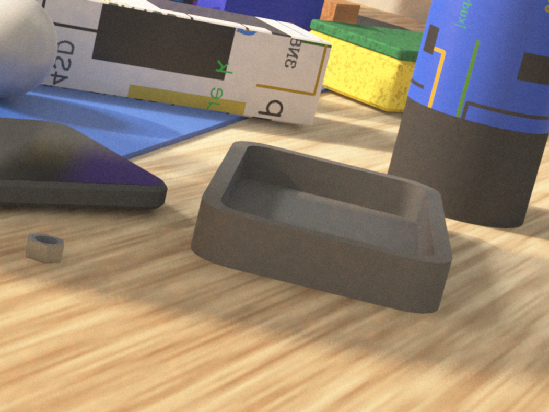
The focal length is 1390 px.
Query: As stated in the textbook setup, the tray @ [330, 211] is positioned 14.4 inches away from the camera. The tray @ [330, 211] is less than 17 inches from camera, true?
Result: yes
